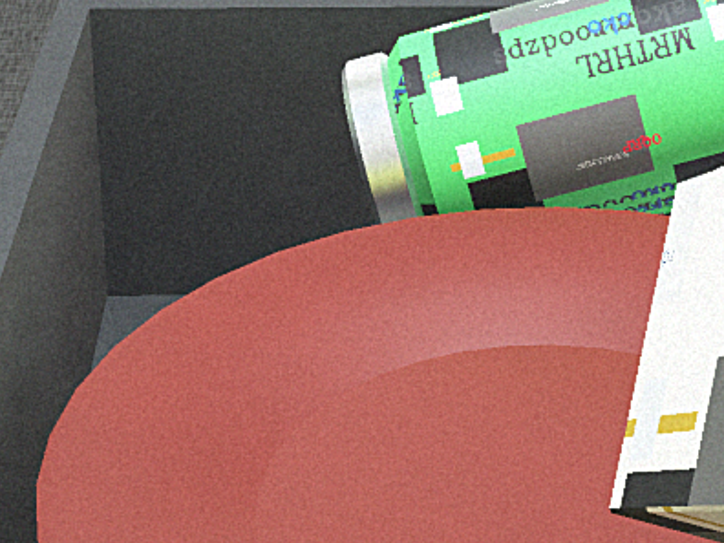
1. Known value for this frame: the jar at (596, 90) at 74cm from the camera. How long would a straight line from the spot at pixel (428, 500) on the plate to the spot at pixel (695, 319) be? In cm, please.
15.4 centimetres
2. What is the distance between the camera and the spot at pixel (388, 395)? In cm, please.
66.9 centimetres
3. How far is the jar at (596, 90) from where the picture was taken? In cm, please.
74 centimetres
